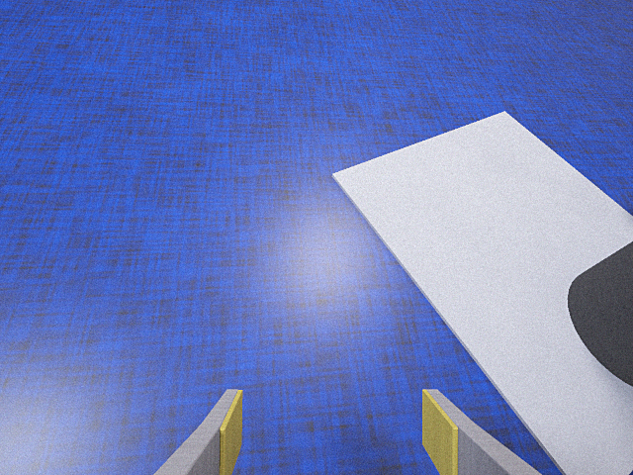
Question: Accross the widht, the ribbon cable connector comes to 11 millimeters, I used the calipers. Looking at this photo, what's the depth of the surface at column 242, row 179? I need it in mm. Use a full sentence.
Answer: The surface at column 242, row 179 sits 273 millimeters from the camera.

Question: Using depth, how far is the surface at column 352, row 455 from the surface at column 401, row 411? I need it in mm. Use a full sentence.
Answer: As the crow flies, the surface at column 352, row 455 to the surface at column 401, row 411 is 35 millimeters.

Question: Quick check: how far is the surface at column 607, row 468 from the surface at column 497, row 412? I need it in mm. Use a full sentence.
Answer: From the surface at column 607, row 468 to the surface at column 497, row 412 it is 60 millimeters.

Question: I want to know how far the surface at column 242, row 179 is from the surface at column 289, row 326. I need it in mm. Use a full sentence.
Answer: The Euclidean distance from the surface at column 242, row 179 to the surface at column 289, row 326 measures 122 millimeters.

